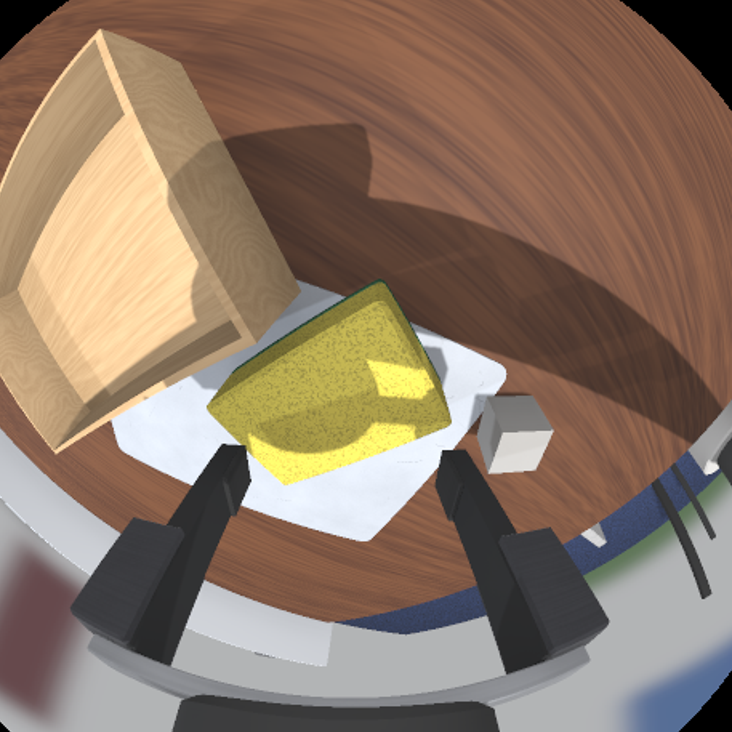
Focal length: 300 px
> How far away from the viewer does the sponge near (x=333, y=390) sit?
11.5 cm
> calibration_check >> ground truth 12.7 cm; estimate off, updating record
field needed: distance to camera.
12.7 cm
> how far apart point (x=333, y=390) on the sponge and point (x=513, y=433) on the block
9.8 cm
